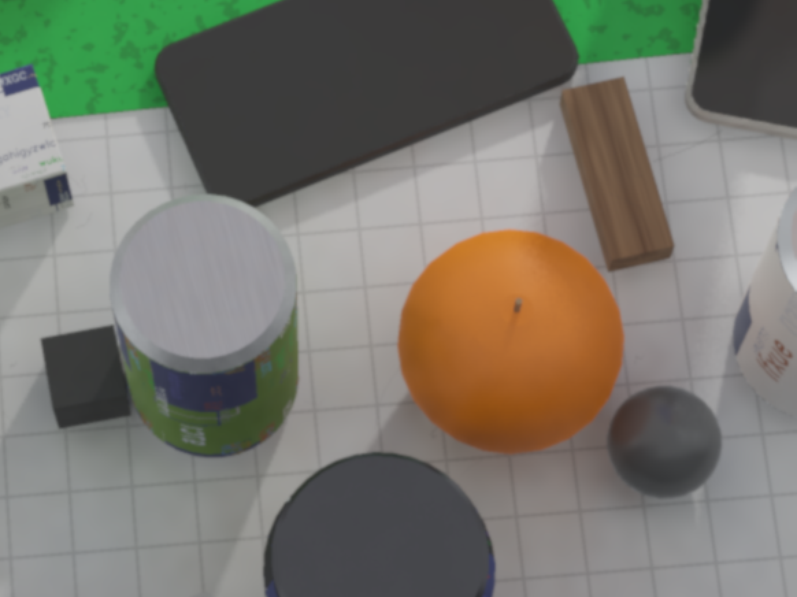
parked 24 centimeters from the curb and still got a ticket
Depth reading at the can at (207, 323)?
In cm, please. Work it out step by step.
Actual size ≈ 6.3 cm
Edge pixels: (116, 328), (295, 323)
Apparent size = √((295 - 116)² + (328 - 323)²) = 179 px
Focal length ≈ 2870 px
Distance = focal length × actual size / apparent size = 2870 × 6.3 / 179 = 101.0 cm
